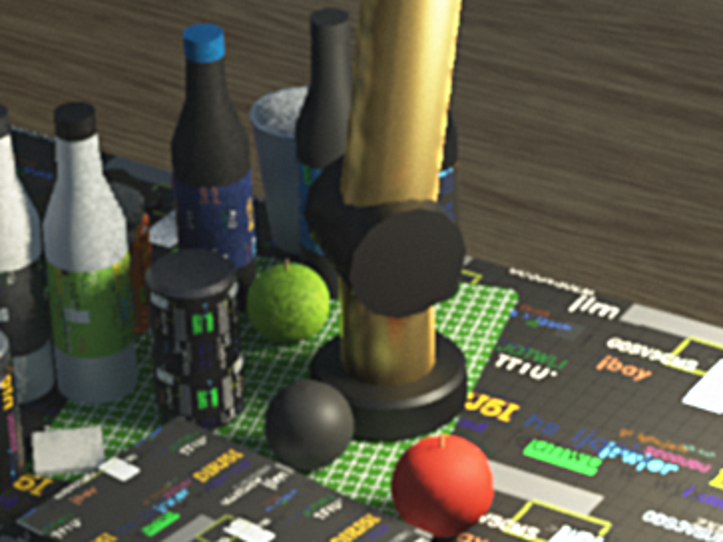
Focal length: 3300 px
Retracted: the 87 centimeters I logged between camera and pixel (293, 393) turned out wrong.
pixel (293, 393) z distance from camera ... 235 centimeters
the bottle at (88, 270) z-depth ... 240 centimeters
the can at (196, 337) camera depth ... 238 centimeters
